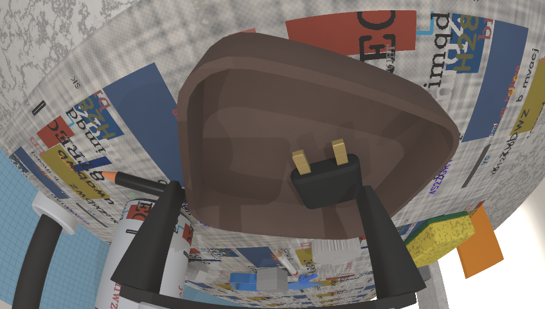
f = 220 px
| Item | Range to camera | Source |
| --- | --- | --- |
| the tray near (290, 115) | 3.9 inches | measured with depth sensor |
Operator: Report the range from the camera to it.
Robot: 3.9 inches
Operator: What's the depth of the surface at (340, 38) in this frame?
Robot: 3 inches
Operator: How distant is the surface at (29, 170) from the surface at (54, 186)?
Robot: 1.7 inches
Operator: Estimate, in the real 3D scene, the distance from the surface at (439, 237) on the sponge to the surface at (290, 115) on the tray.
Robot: 8.2 inches
